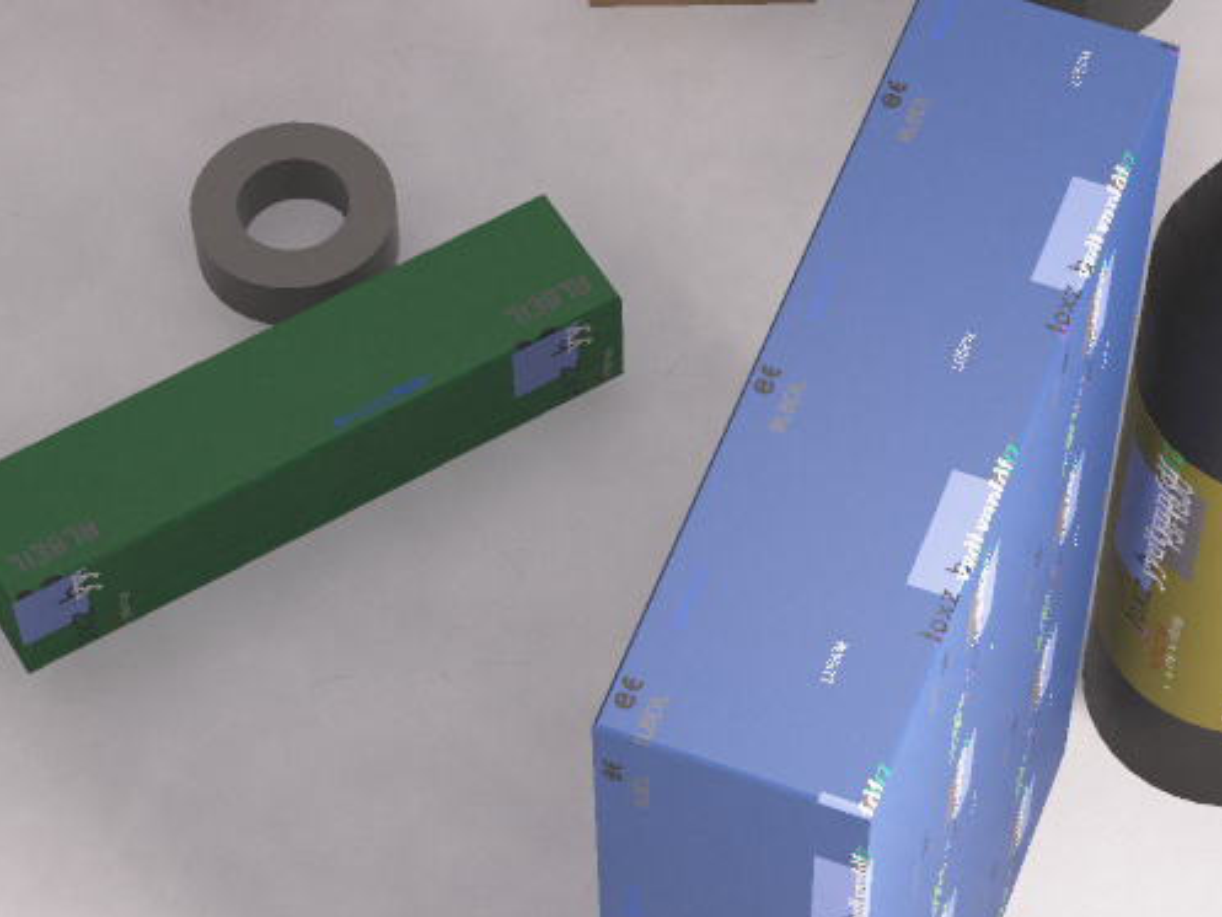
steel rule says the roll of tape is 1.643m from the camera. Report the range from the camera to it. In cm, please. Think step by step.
Depth = 164.3 cm (as stated)
There's nothing to calculate: the depth is 164.3 cm.
